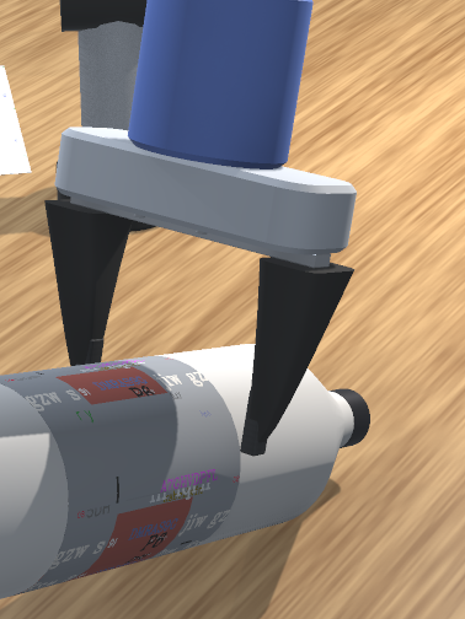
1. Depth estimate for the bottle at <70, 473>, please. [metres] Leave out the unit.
0.739
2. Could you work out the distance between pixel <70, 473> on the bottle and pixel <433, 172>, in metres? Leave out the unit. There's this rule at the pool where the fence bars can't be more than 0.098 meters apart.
0.642
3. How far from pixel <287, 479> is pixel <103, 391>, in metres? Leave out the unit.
0.121
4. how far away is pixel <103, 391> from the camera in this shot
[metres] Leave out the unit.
0.782
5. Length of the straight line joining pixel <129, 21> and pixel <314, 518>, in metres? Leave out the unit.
0.385
